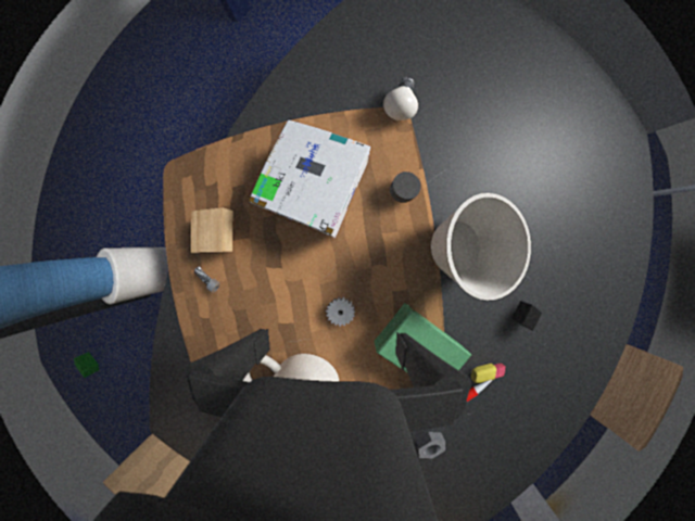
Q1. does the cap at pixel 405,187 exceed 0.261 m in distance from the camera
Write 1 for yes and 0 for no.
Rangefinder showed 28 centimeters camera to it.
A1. 1

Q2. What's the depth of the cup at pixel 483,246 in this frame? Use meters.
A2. 0.295 m

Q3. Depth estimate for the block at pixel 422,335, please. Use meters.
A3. 0.274 m

